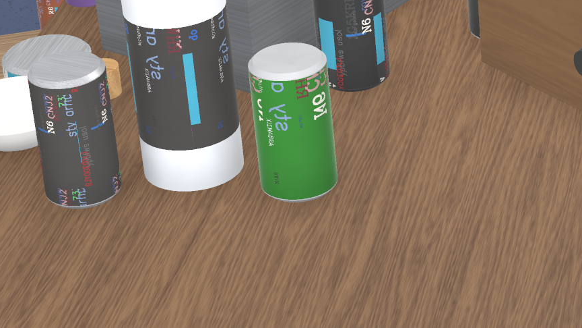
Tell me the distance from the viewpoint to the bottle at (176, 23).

1.86 m

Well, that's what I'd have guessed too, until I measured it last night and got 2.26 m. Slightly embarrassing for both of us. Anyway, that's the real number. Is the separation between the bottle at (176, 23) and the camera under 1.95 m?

no

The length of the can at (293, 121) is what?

0.16 m

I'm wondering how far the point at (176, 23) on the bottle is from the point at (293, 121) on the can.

0.15 m

